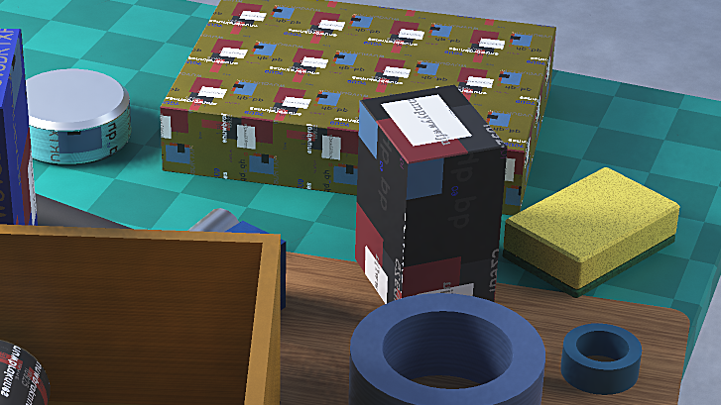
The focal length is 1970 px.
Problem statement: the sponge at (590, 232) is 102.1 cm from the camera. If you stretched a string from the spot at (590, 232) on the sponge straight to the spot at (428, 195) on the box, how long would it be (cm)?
~11.3 cm.
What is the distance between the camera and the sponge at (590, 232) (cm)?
102.1 cm.
